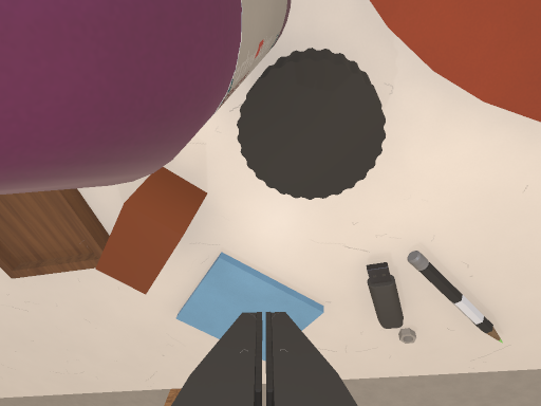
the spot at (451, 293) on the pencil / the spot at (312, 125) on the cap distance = 135 millimeters.
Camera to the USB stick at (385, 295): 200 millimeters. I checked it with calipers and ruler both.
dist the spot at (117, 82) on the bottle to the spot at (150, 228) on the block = 131 millimeters.
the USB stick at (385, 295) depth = 200 millimeters.
